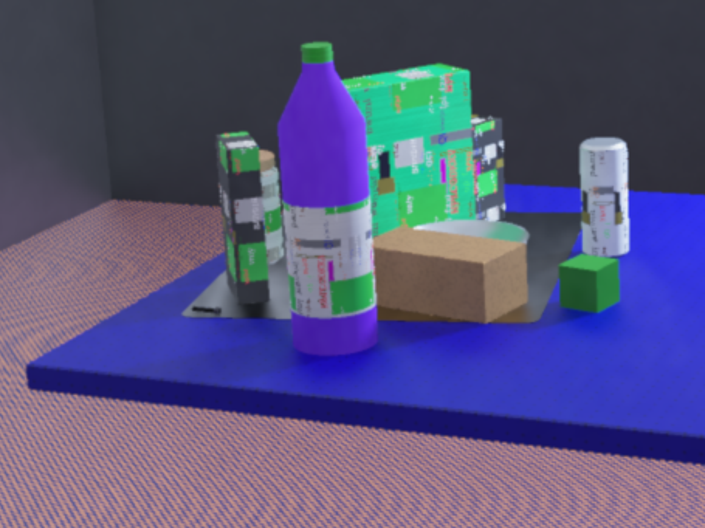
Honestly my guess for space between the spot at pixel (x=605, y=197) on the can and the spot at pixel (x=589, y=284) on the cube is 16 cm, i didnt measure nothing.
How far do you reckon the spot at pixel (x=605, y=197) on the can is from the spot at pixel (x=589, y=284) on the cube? roughly 20 cm
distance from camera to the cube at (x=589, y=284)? 208 cm.
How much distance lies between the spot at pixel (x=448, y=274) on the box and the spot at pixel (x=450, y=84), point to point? The distance is about 32 cm.
